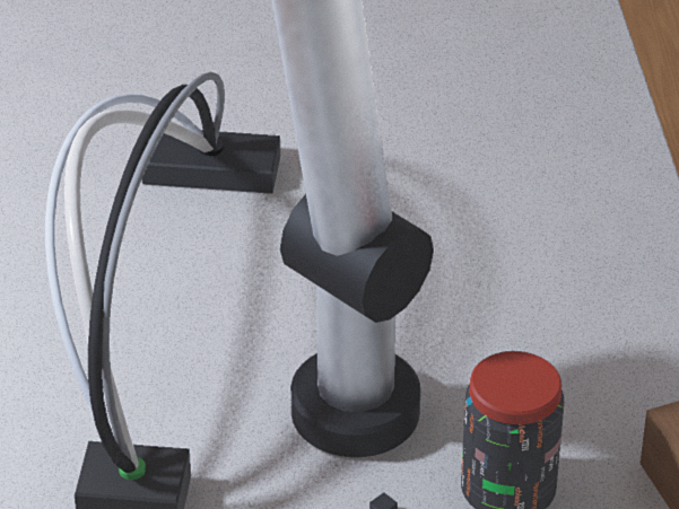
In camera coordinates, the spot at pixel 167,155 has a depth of 7.5 feet.
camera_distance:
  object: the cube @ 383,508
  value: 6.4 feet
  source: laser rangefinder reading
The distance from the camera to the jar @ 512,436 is 6.2 feet.
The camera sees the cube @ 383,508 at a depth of 6.4 feet.
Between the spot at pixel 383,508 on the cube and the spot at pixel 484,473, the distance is 0.3 feet.
